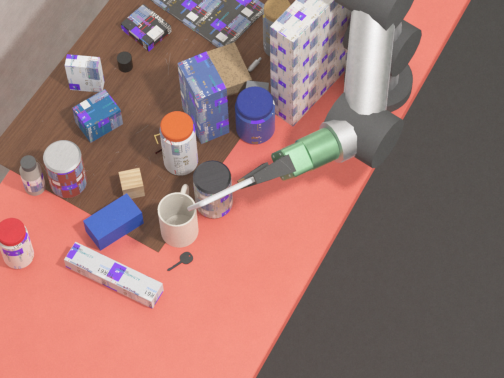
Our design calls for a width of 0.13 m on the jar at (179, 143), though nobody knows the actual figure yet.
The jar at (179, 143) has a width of 0.07 m.
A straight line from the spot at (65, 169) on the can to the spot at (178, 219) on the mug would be 0.24 m long.
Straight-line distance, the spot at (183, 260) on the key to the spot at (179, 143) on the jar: 0.23 m.
